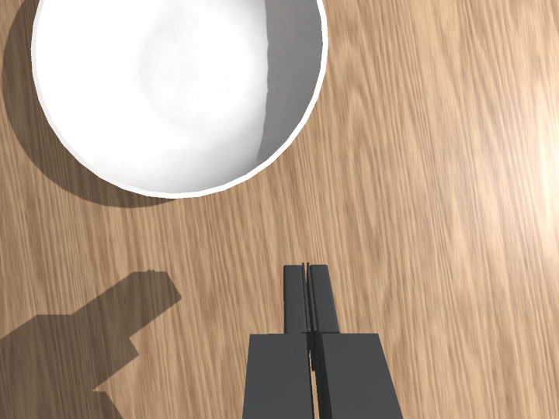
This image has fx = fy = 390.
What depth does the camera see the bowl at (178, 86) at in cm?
26.3 cm
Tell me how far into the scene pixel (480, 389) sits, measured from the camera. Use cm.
25.2 cm
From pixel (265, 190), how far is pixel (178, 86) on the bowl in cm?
9.1 cm
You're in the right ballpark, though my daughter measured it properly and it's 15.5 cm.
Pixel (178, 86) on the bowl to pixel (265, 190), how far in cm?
15.5 cm
